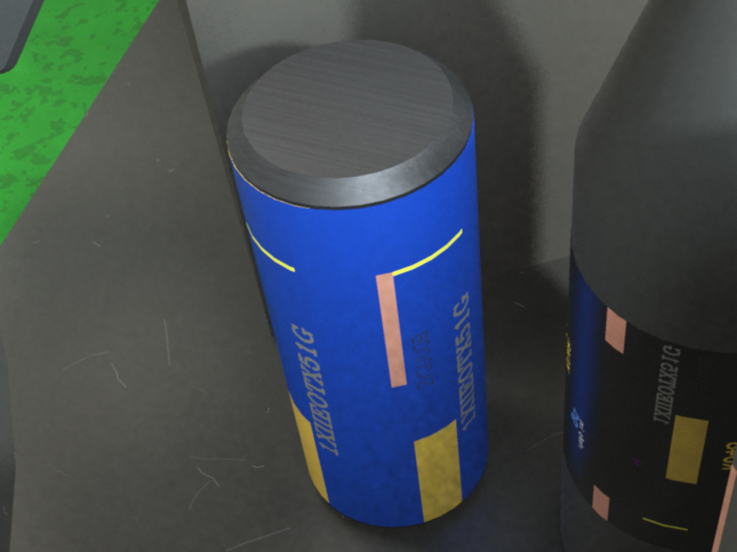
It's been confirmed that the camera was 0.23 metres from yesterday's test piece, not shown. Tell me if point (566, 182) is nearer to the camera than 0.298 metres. no
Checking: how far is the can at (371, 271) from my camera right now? It's roughly 0.25 metres from the lens.
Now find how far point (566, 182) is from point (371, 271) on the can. They're about 0.137 metres apart.
